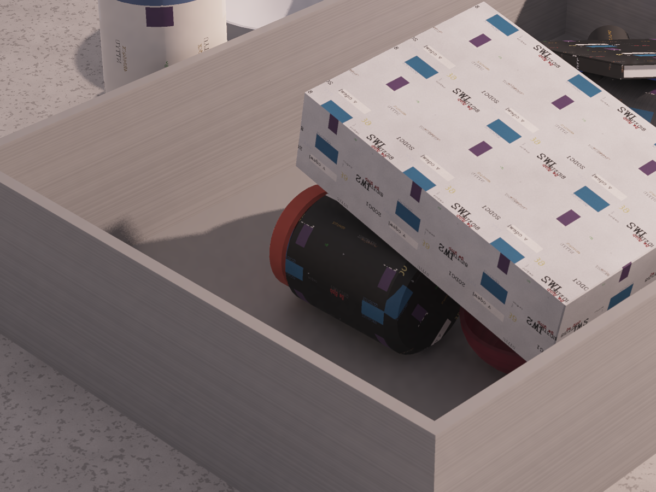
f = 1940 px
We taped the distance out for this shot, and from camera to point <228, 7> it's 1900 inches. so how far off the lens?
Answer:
About 63 inches, going by the photo. Is 1900 inches a typo?
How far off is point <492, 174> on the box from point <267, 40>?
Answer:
Approximately 11 inches.
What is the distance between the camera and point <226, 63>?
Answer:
Approximately 52 inches.
